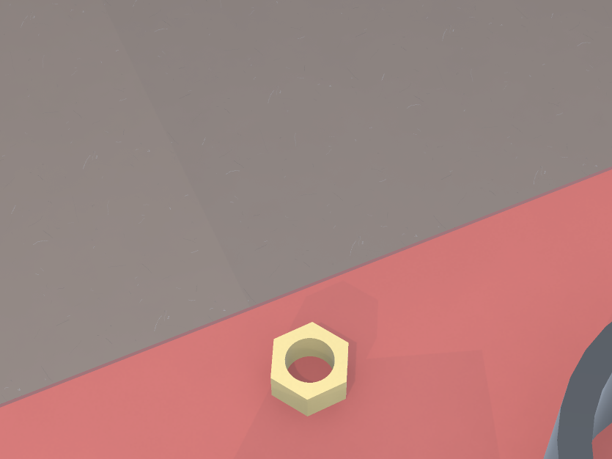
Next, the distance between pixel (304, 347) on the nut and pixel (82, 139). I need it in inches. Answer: About 45.6 inches apart.
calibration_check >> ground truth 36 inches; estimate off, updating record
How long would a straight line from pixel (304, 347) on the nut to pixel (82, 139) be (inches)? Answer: Straight line: 36 inches.
